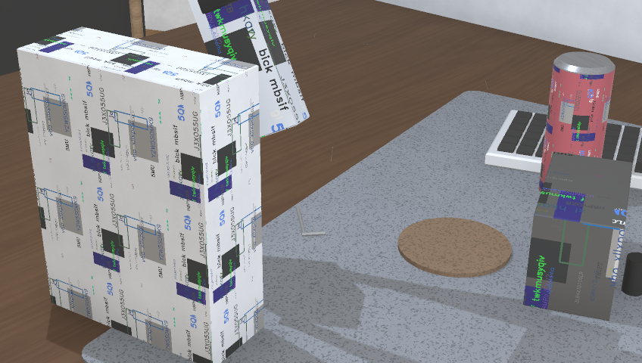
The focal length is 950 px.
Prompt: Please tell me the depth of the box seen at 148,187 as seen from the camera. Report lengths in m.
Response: Roughly 0.619 metres

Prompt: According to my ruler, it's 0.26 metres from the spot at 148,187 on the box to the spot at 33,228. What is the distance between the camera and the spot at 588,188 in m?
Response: Roughly 0.729 metres

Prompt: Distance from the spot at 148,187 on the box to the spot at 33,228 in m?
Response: 0.26 metres

